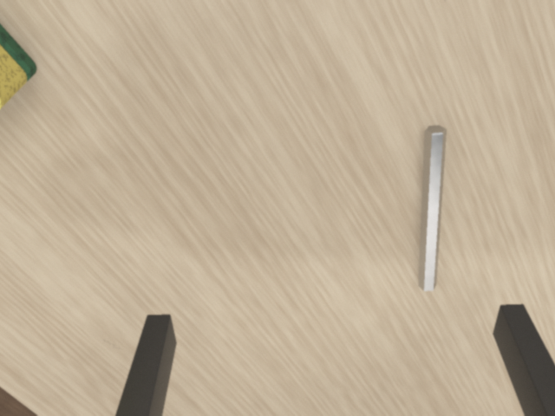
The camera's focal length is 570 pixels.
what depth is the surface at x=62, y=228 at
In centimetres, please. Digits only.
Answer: 19.3
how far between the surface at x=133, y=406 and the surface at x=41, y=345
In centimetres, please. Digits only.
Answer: 10.7
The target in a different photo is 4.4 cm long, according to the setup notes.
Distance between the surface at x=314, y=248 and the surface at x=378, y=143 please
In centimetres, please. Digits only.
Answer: 4.5
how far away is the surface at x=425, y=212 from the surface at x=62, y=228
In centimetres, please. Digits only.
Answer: 12
